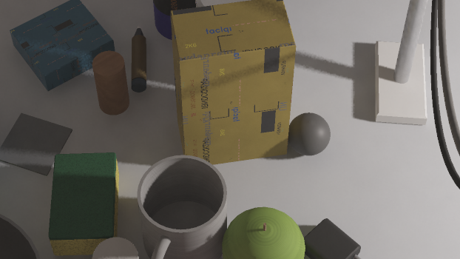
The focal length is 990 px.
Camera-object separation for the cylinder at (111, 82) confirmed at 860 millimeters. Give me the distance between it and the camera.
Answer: 860 millimeters
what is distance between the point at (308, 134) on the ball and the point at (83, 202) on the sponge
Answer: about 198 millimeters
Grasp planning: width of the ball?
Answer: about 35 millimeters
